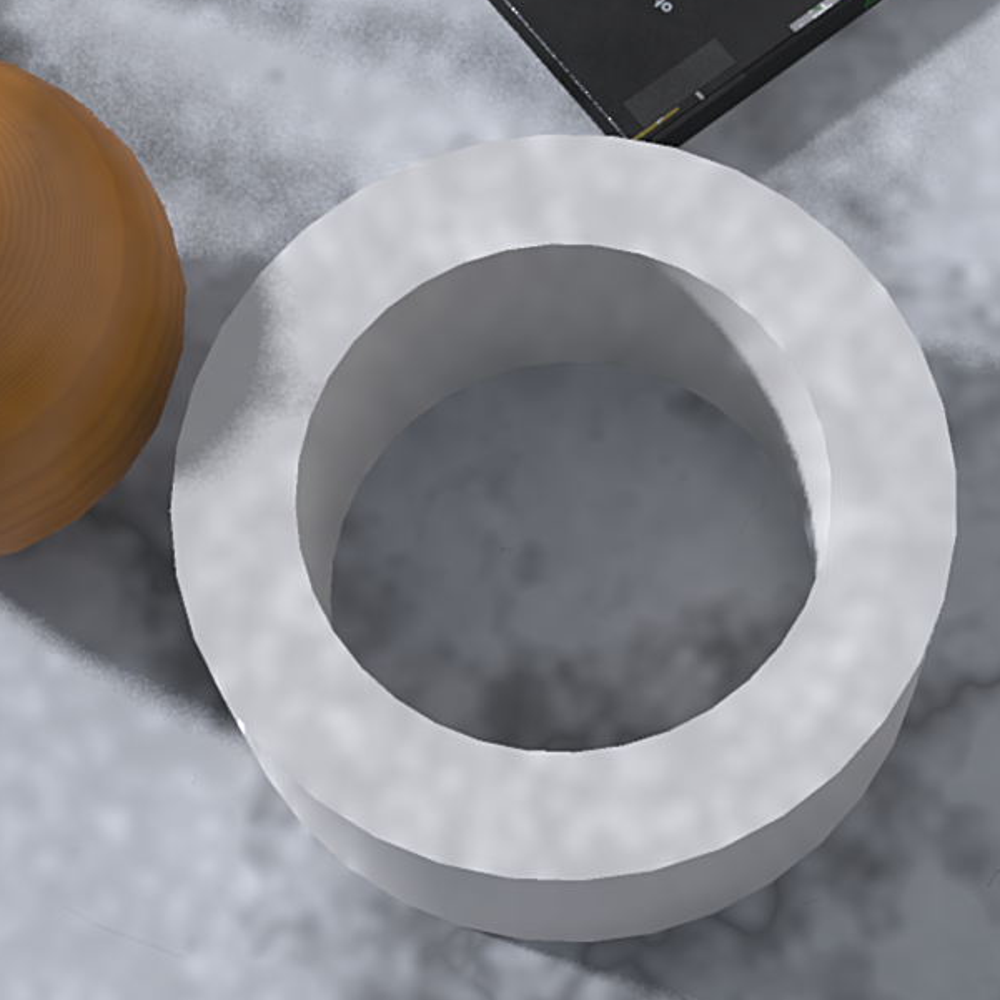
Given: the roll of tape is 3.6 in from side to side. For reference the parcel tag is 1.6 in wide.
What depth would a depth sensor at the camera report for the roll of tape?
14.5 in
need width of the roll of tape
3.6 in
